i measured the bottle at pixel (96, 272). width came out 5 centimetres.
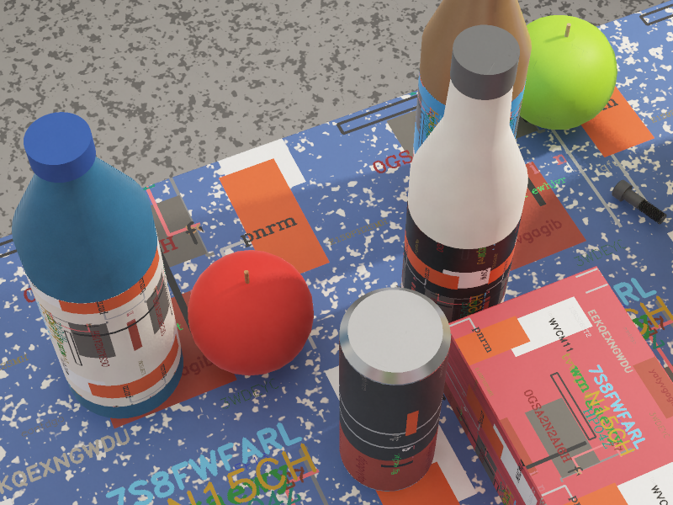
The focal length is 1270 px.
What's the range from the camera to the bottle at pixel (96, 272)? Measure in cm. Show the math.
Real size = 5.0 cm, as given
Endpoints: (31, 288), (157, 240)
Size in the image = sqrt((157 - 31)**2 + (288 - 240)**2) = 135 px
Distance from the camera = focal length * real size / size in the image = 1270 * 5.0 / 135 = 47.0 cm
